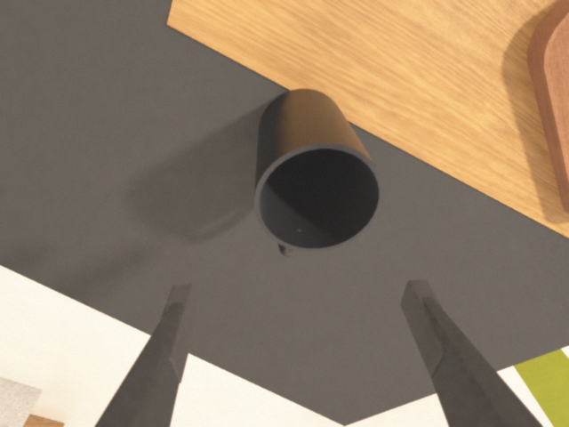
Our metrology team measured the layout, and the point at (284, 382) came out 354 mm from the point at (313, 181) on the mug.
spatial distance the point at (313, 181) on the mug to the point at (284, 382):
354 mm.
